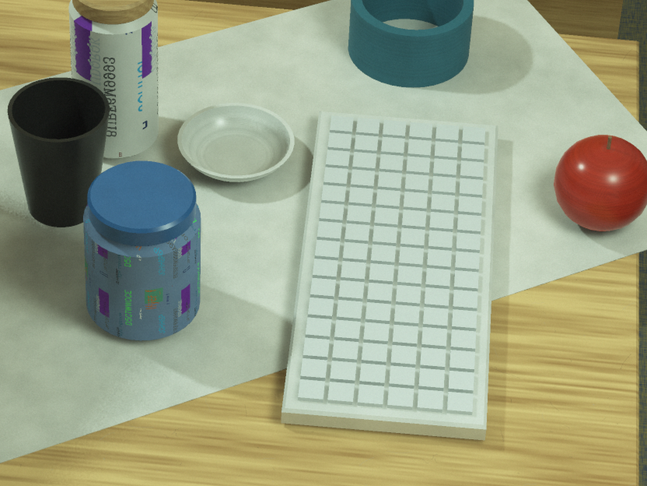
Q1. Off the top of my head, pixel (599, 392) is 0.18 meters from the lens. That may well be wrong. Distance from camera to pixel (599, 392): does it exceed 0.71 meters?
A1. yes

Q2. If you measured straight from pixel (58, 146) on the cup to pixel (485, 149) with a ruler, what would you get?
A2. 0.32 meters

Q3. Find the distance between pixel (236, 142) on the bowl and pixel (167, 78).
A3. 0.09 meters

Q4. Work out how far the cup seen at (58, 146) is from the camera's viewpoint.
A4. 1.63 meters

